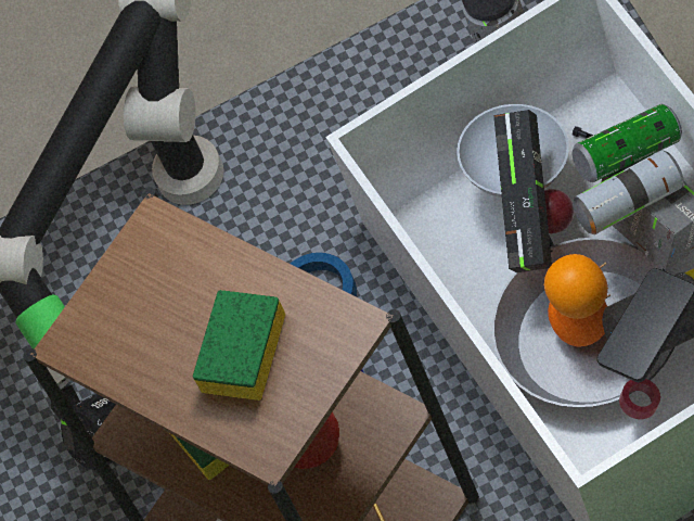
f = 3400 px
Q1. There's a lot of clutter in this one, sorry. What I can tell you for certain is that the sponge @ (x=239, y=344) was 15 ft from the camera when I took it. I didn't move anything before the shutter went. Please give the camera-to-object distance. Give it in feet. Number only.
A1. 15

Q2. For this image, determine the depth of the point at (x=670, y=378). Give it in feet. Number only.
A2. 16.8

